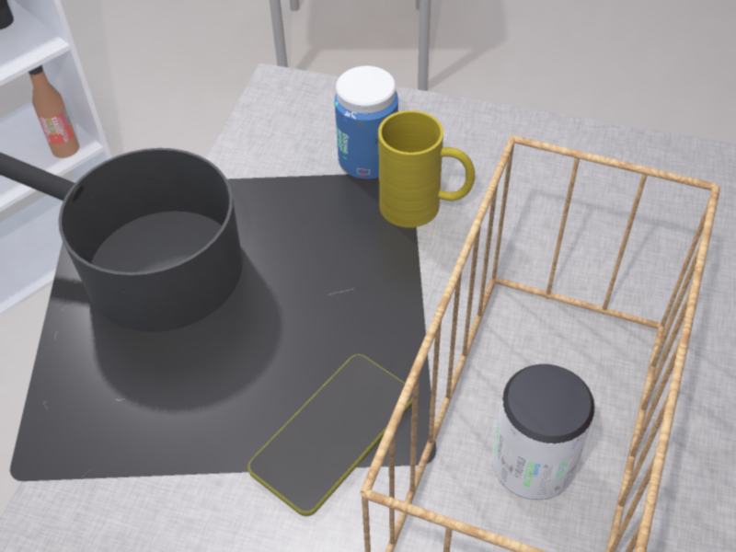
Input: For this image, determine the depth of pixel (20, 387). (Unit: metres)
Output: About 1.947 meters.
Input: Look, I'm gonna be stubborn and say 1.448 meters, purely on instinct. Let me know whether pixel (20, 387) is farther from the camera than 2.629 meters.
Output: Nope
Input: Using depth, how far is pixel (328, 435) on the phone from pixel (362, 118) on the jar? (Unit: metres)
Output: I get 0.344 meters.
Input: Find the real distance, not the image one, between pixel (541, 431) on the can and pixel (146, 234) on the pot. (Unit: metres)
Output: 0.499 meters
